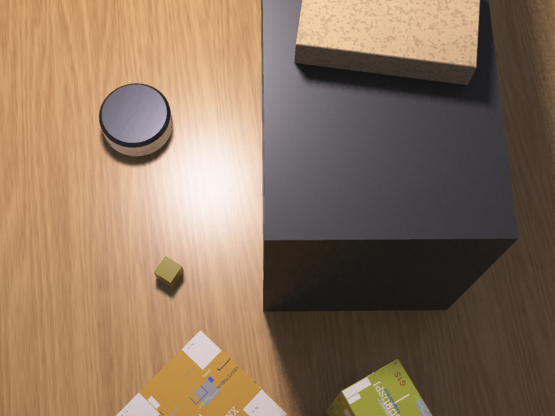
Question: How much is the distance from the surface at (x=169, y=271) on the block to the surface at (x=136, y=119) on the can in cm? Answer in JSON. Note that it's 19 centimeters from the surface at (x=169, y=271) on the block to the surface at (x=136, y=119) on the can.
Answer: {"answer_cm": 19}

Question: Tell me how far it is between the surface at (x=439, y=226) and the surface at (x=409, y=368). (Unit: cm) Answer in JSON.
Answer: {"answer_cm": 28.1}

